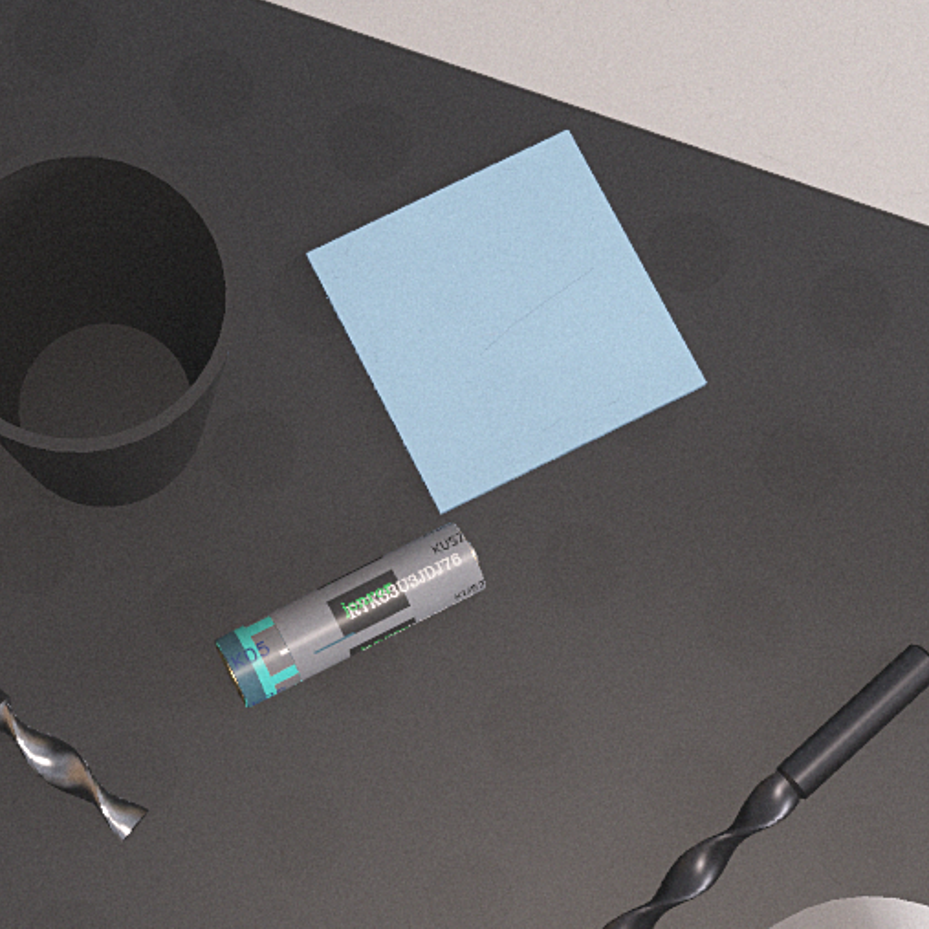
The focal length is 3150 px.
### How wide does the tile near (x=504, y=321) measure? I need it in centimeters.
7.4 centimetres

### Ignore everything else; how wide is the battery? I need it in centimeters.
1.7 centimetres

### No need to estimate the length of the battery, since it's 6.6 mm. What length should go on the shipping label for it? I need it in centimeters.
About 6.6 centimetres, going by the photo. Is 6.6 mm a typo?

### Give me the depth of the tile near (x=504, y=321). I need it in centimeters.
79.1 centimetres

